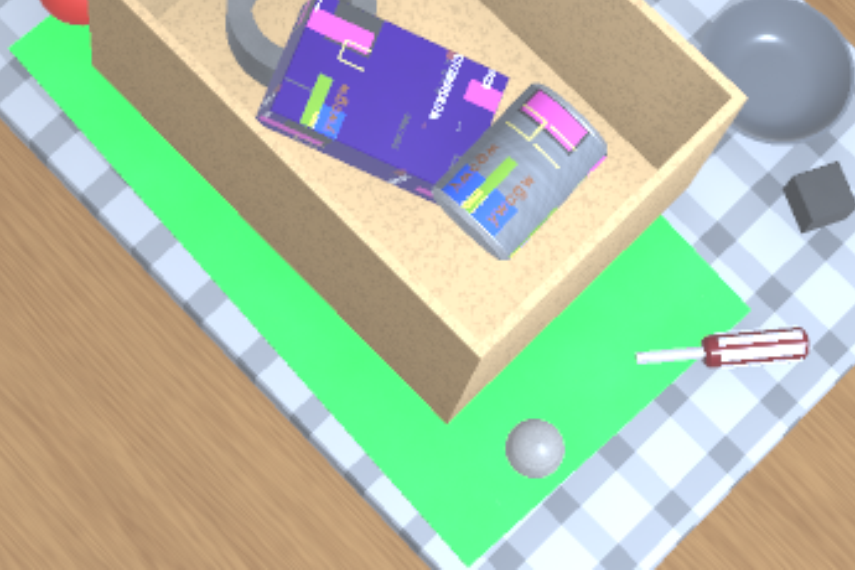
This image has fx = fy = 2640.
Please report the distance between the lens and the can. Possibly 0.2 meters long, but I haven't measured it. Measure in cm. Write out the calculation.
Real size ≈ 11.4 cm
Edge pixels: (463, 231), (576, 112)
Size in the image = √((576 - 463)² + (231 - 112)²) = 164 px
Depth = focal length × real size / size in the image = 2640 × 11.4 / 164 = 183.5 cm
